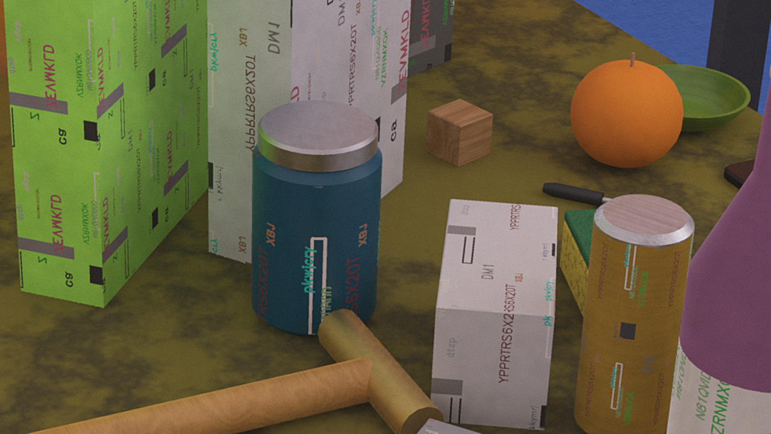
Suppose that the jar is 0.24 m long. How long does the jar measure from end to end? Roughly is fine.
0.24 m
